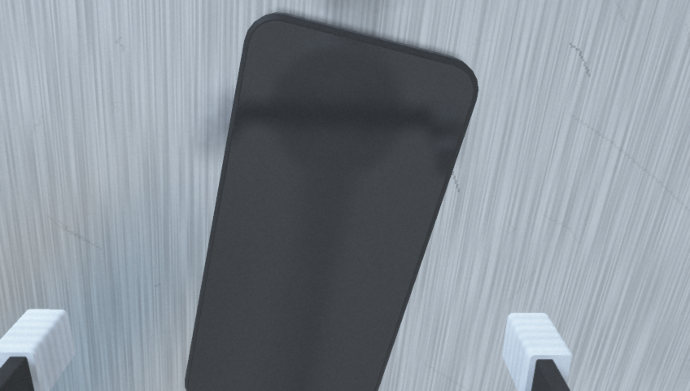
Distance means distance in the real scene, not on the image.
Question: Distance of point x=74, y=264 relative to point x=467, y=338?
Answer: approximately 15.6 cm

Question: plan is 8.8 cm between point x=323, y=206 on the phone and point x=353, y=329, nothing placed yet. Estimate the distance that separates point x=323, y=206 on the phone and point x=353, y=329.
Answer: approximately 5.2 cm

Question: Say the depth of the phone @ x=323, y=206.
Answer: approximately 19.8 cm

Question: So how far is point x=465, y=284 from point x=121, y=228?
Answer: approximately 13.1 cm

